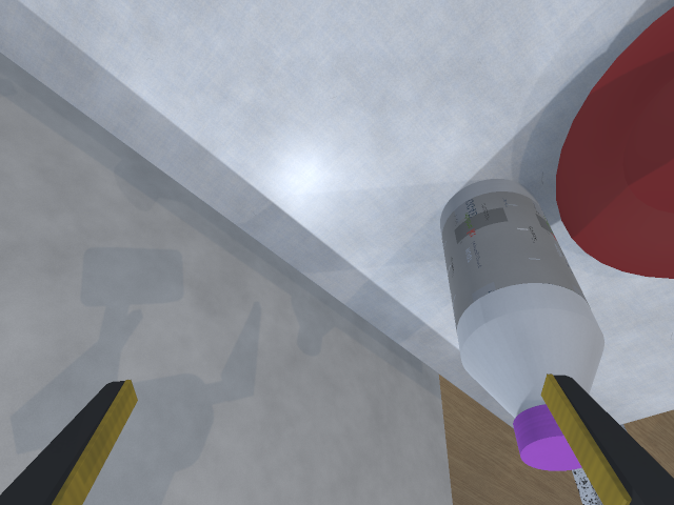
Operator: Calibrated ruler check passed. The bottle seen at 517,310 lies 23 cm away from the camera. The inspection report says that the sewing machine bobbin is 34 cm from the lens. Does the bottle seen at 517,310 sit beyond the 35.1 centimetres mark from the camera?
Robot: nope
